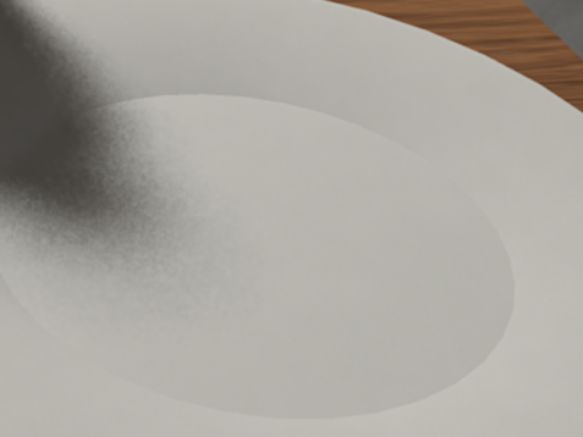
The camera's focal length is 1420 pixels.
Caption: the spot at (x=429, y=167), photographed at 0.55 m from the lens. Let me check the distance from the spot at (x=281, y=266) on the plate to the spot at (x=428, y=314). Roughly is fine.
0.05 m
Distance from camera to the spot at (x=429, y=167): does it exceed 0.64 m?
no
